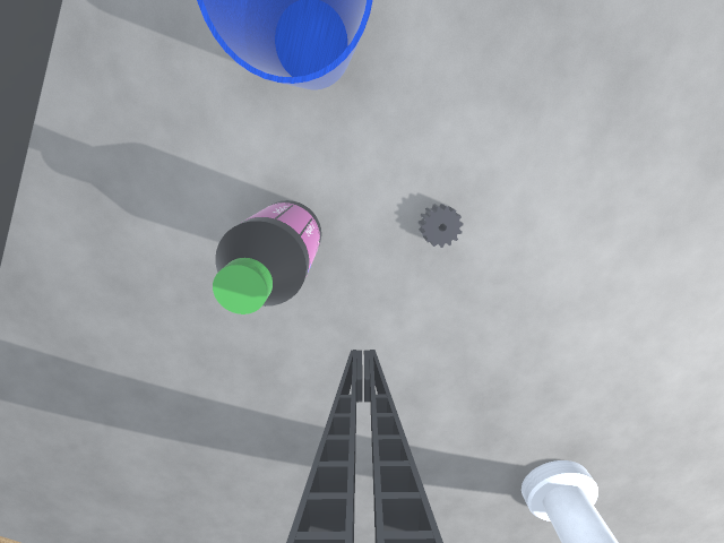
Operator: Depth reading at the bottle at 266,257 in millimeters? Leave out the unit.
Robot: 193
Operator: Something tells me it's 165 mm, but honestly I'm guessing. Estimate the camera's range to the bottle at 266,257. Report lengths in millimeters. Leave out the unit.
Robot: 193
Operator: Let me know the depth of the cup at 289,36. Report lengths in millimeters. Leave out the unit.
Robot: 249
